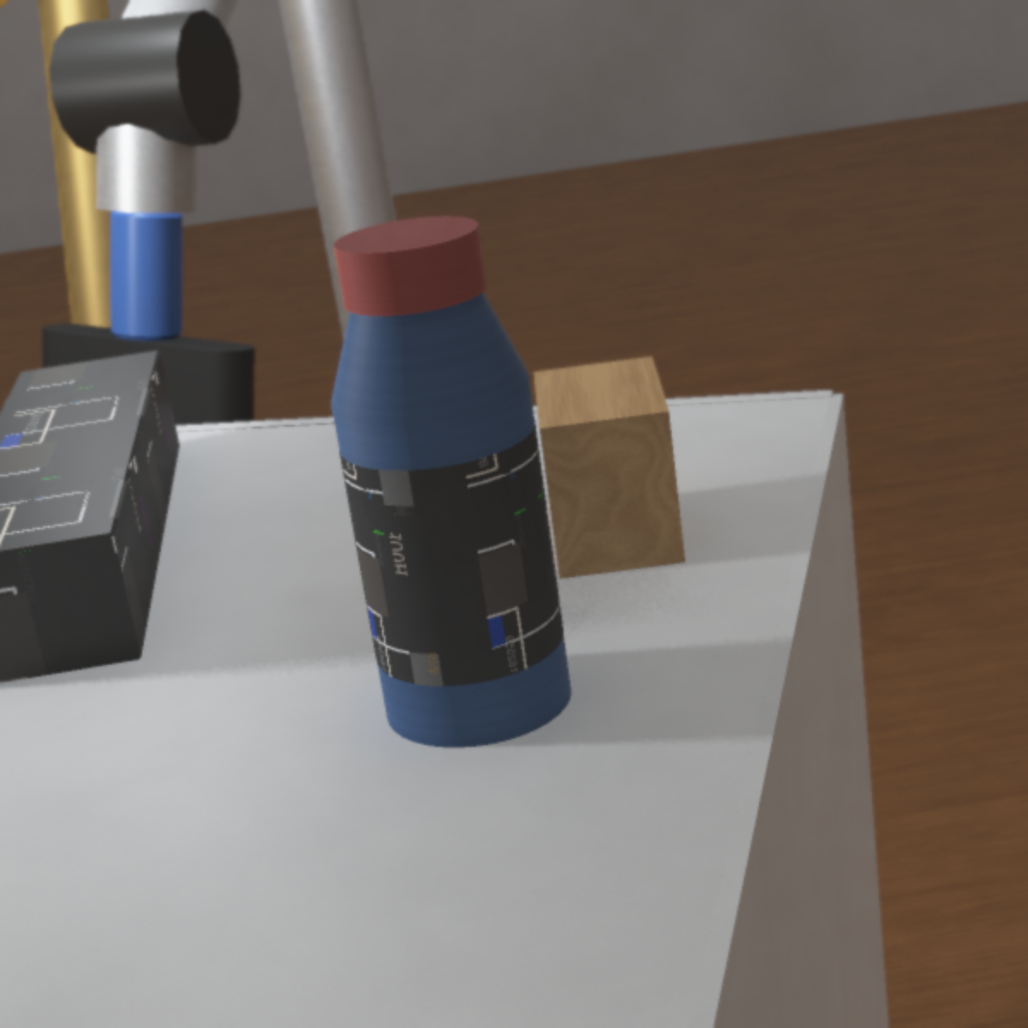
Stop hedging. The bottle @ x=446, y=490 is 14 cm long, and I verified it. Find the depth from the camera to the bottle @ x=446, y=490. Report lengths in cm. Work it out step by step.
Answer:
Actual size = 14.0 cm (your figure)
Opposite edges: (401, 220), (488, 744)
Size in the image = sqrt((488 - 401)^2 + (744 - 220)^2) = 531 px
Focal length ≈ 1840 px
Distance = focal length * actual size / size in the image = 1840 * 14.0 / 531 = 48.5 cm
